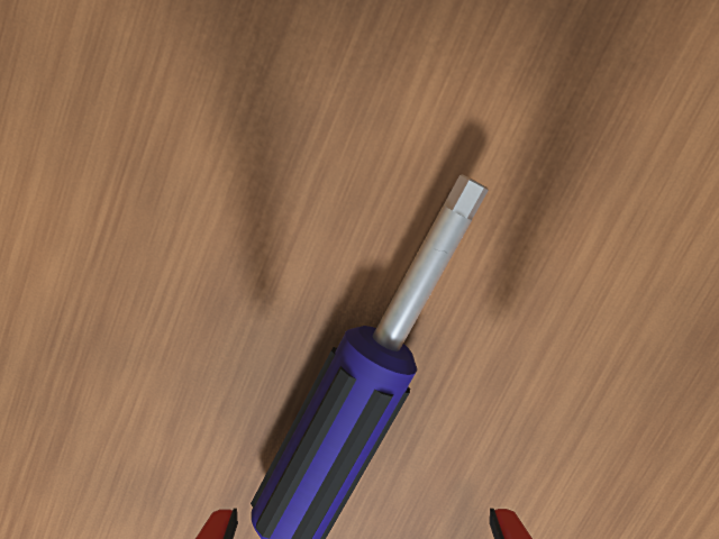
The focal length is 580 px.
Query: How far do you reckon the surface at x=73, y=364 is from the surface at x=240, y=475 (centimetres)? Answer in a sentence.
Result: The Euclidean distance from the surface at x=73, y=364 to the surface at x=240, y=475 measures 6.8 cm.
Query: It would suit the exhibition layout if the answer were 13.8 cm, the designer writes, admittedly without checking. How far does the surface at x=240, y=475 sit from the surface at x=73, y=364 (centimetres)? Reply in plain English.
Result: Straight-line distance, the surface at x=73, y=364 to the surface at x=240, y=475: 6.8 cm.
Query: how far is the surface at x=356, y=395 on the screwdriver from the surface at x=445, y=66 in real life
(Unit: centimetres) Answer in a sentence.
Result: The distance from the surface at x=356, y=395 on the screwdriver to the surface at x=445, y=66 is 9.8 cm.
